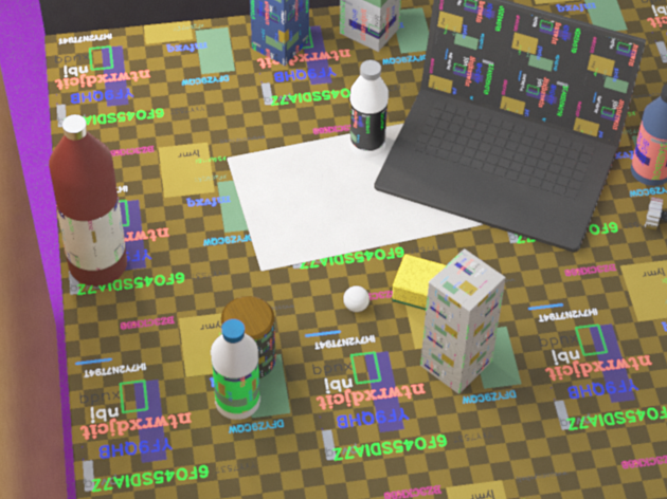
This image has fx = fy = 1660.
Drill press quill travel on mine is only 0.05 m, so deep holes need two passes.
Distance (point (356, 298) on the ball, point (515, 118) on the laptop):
0.45 m
